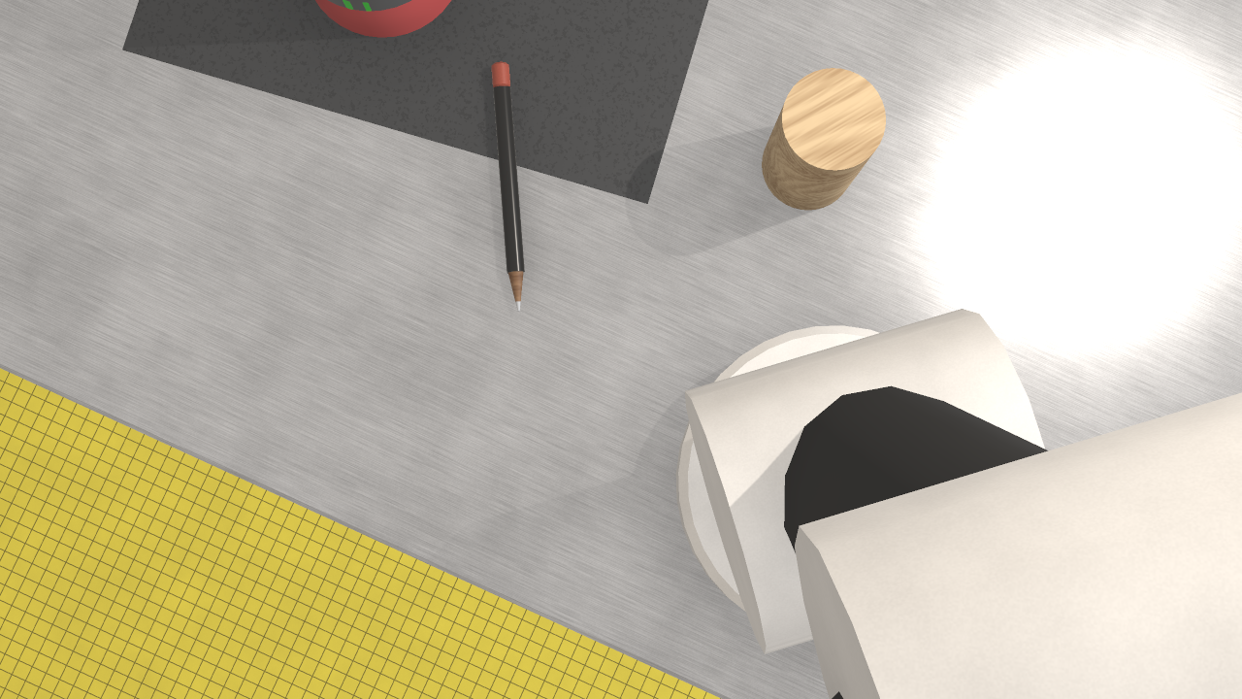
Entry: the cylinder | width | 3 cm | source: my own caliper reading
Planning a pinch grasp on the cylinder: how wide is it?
3 cm
